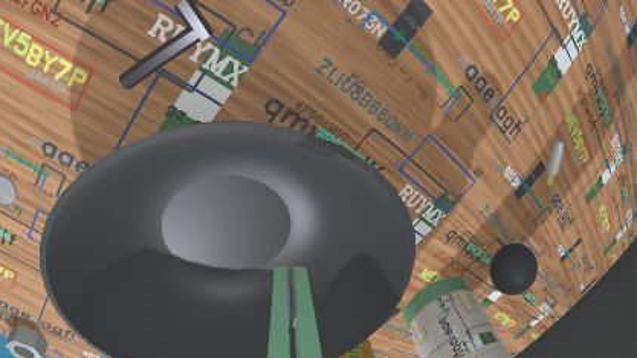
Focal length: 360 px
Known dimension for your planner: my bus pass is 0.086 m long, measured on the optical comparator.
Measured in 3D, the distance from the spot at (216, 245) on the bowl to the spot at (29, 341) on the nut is 0.193 m.
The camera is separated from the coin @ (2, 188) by 0.147 m.
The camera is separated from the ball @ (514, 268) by 0.25 m.
